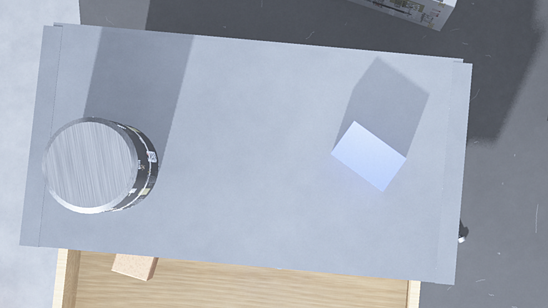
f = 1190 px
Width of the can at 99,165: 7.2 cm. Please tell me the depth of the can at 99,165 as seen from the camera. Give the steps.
Physical size = 7.2 cm, as given
Edge pixels: (95, 117), (104, 211)
Apparent size = sqrt((104 - 95)**2 + (211 - 117)**2) = 94 px
Distance from the camera = focal length * physical size / apparent size = 1190 * 7.2 / 94 = 91.1 cm
